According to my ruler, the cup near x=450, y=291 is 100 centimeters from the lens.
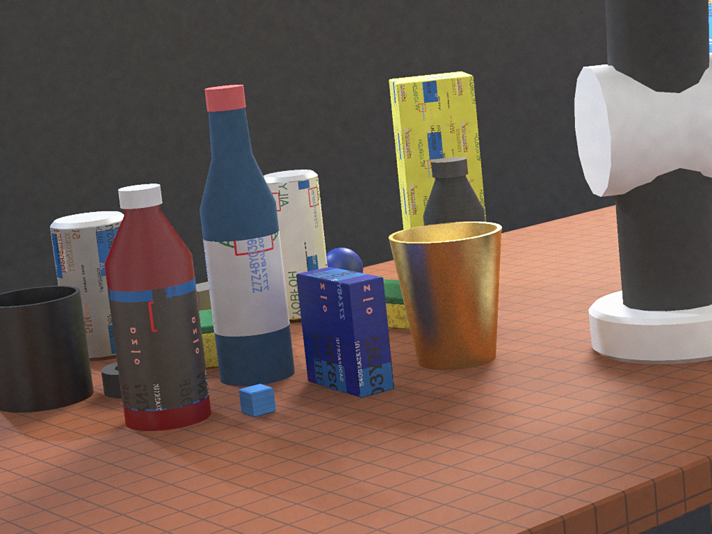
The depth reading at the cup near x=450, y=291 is 100 centimeters.
